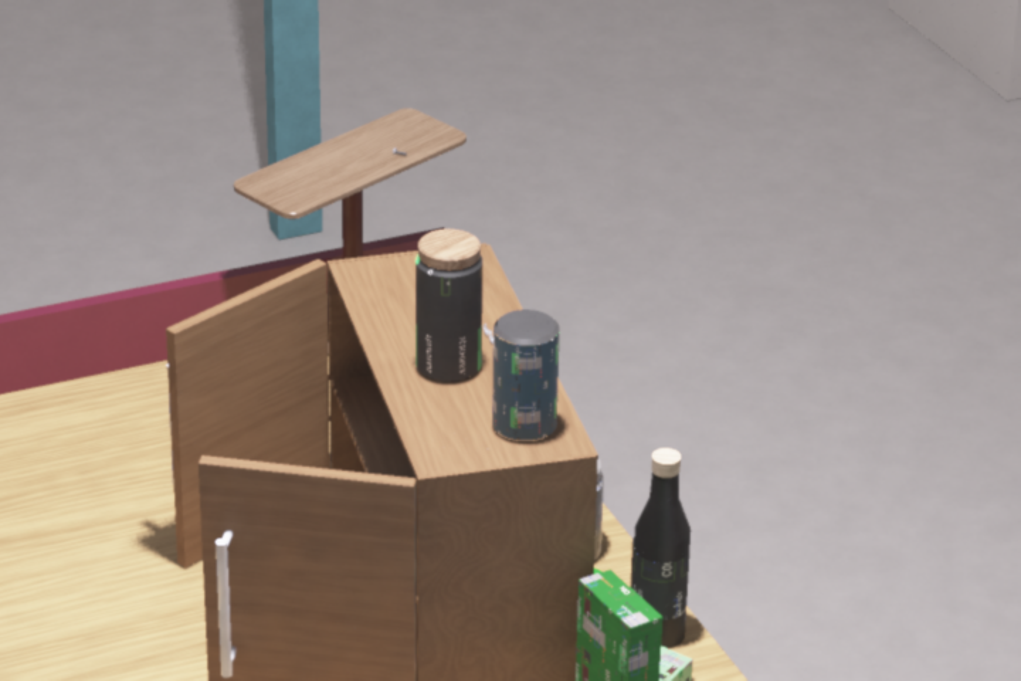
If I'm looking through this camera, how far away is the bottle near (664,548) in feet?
10.6 feet

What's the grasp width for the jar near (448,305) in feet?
0.2 feet

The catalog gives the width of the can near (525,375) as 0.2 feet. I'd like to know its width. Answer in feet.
0.2 feet

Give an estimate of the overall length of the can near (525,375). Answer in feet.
0.4 feet

